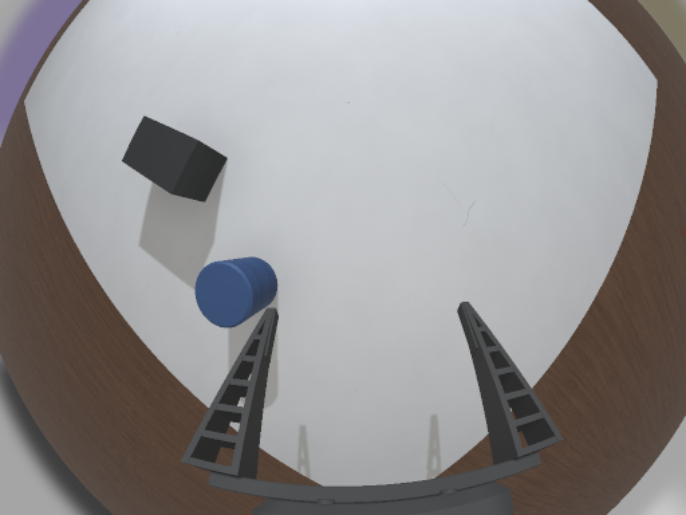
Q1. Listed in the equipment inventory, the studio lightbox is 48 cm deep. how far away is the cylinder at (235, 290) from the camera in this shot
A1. 14.2 cm

